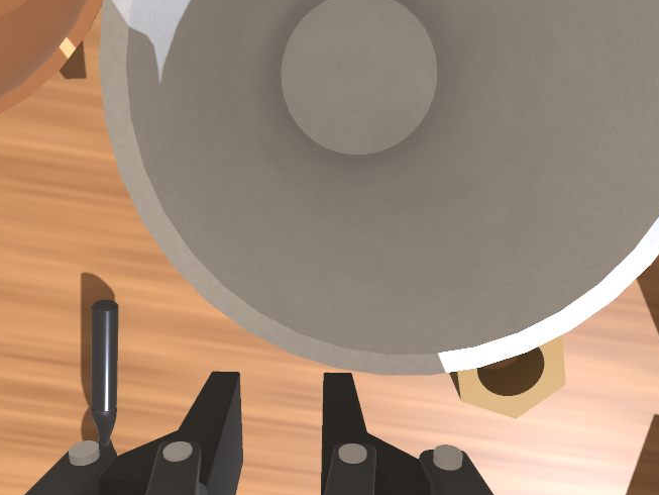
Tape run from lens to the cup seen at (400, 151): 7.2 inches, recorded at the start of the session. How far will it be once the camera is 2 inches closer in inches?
5.2 inches
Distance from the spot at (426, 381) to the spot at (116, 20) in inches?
7.1 inches
